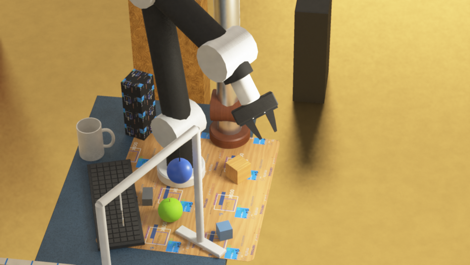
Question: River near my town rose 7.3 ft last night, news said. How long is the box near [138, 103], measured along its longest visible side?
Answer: 0.7 ft

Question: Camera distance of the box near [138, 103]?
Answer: 11.7 ft

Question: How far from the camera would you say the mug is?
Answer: 11.6 ft

